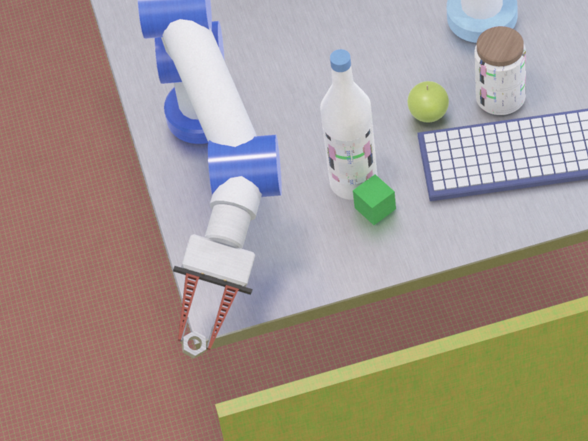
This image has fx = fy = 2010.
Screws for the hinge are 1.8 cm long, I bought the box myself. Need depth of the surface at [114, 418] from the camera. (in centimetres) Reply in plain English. Approximately 381 cm.
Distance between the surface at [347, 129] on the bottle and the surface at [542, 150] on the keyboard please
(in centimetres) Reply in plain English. They're about 34 cm apart.
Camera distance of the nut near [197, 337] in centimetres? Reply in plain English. I'd say 286 cm.
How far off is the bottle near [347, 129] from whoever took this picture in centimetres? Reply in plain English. The camera is 301 cm from the bottle near [347, 129].
